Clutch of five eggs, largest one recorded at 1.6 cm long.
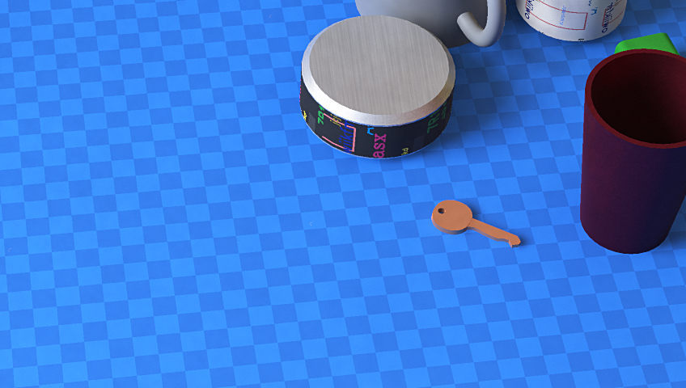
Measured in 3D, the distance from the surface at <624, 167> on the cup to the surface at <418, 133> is 13.2 cm.
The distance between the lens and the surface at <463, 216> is 113.1 cm.
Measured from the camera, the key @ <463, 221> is 112.9 cm away.
